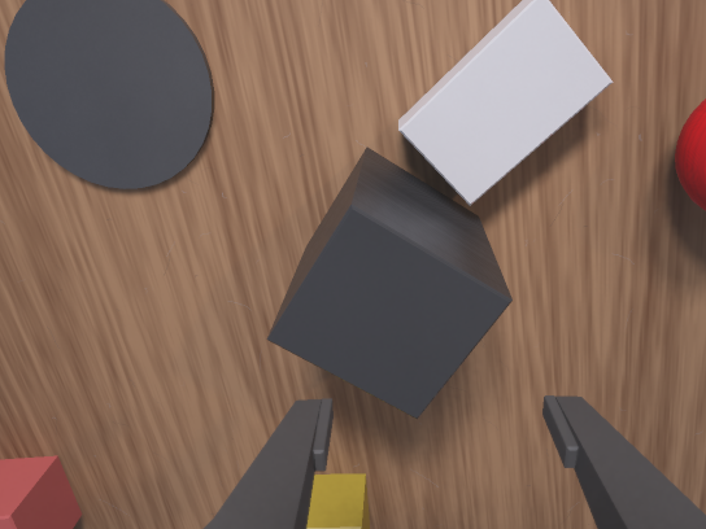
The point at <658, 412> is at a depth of 11.5 in.
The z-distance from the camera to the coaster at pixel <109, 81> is 9.6 in.
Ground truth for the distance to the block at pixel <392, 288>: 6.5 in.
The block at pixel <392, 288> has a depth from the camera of 6.5 in.
